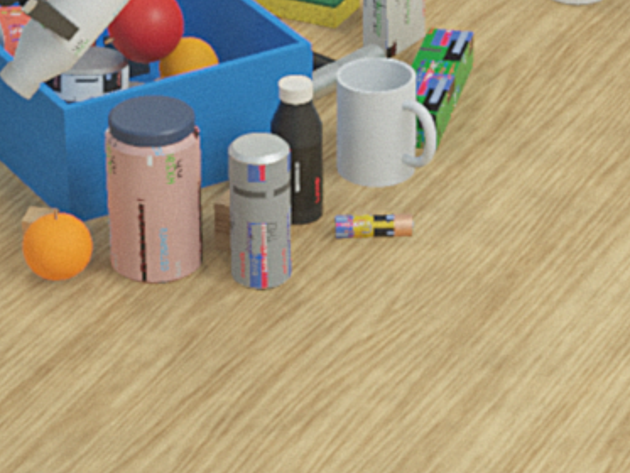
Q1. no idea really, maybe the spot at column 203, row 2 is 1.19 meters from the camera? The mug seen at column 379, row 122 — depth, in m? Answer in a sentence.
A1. The range from the camera to the mug seen at column 379, row 122 is 2.96 meters.

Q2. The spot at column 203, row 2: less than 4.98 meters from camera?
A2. yes

